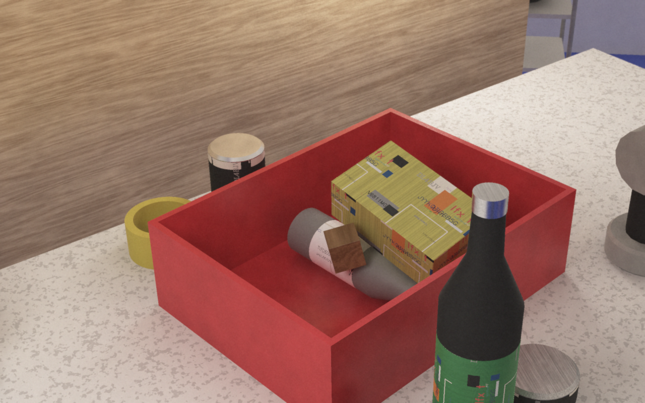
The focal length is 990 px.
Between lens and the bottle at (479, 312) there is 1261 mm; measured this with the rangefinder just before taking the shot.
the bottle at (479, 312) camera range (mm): 1261
